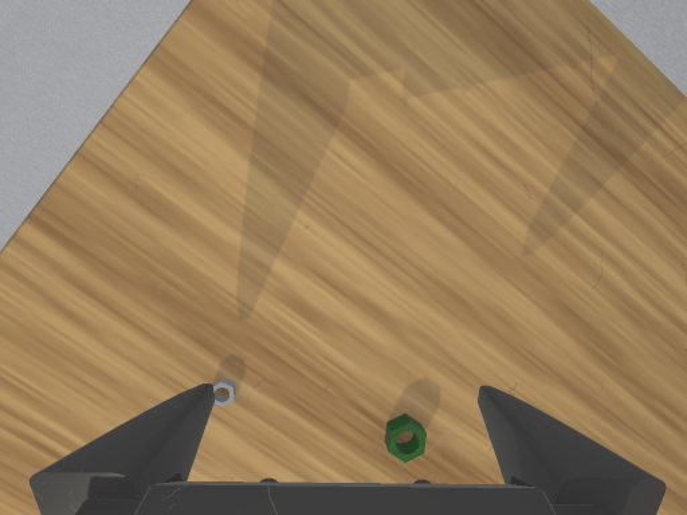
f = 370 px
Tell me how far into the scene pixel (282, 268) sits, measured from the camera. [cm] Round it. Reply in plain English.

That's 16 centimeters.

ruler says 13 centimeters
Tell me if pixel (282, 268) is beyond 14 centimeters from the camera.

no

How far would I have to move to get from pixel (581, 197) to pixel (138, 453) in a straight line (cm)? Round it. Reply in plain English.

16 centimeters

